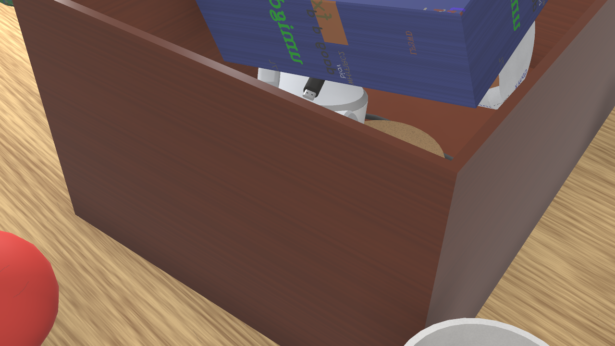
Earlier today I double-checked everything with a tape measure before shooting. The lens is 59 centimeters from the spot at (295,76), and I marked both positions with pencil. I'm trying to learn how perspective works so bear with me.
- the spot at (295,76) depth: 59 centimeters
